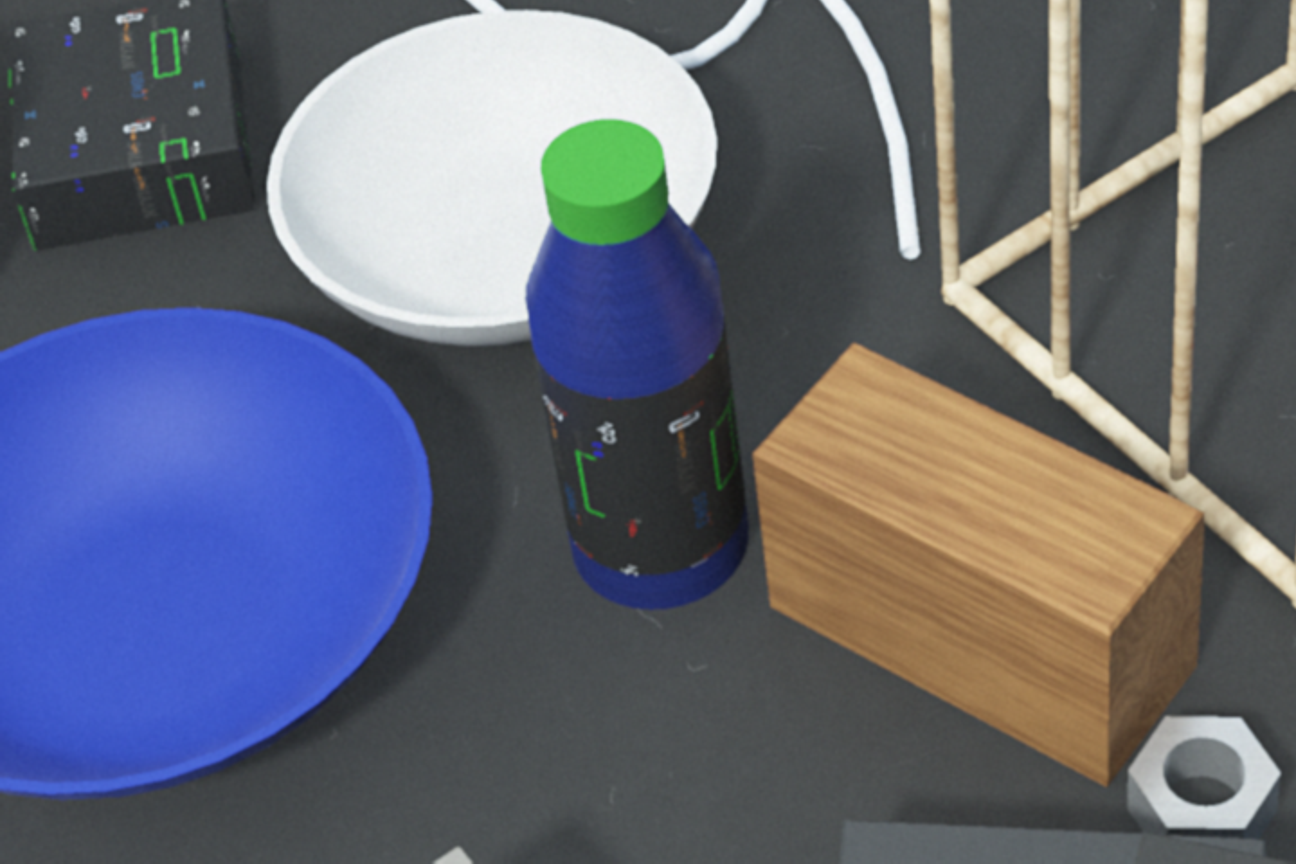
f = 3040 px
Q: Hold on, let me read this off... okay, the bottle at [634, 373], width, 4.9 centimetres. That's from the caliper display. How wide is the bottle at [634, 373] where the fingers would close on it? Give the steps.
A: Actual span = 4.9 cm (given)
No estimate is needed, so the answer is 4.9 cm.
